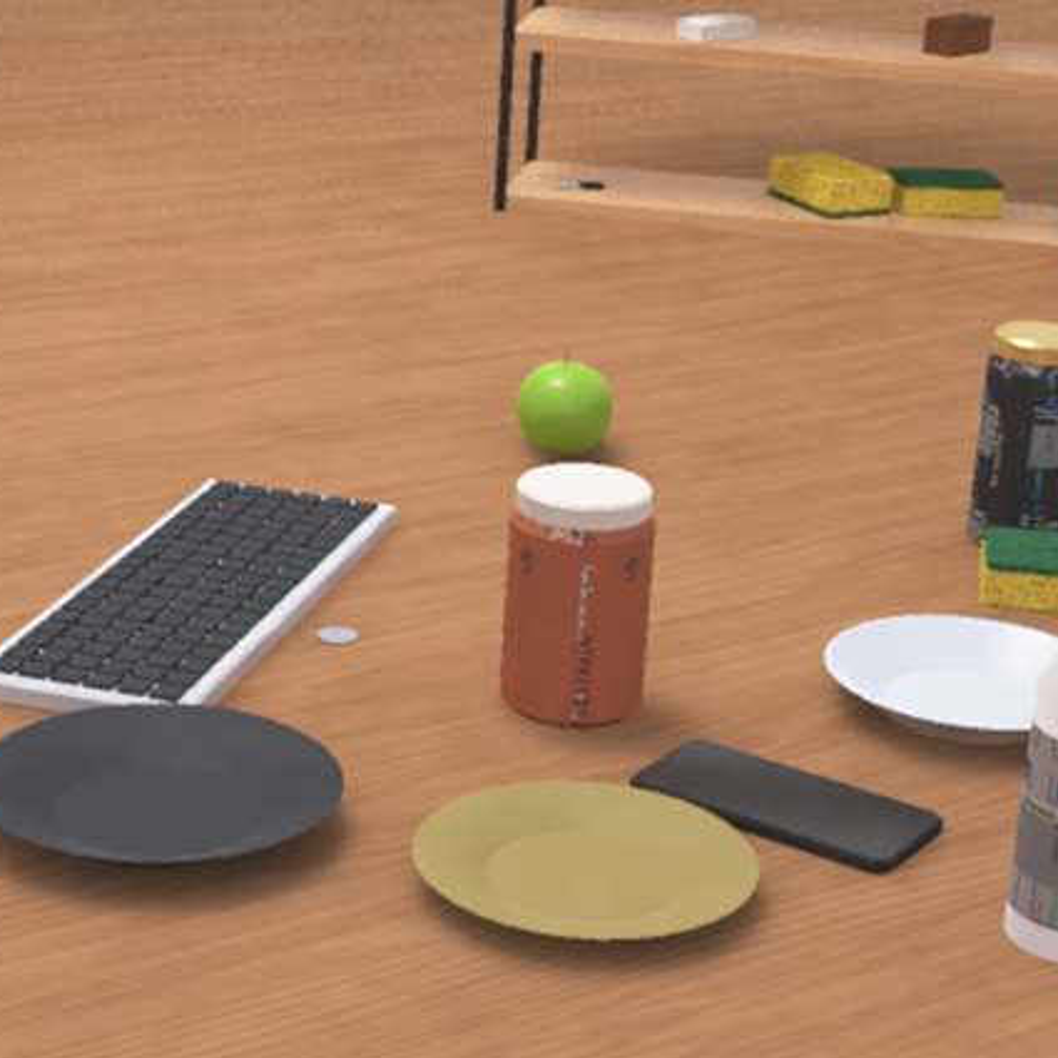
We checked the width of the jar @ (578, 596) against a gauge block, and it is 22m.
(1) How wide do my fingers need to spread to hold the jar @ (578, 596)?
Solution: I think there's been a mix-up: it looks like 0.08m, not 22m.
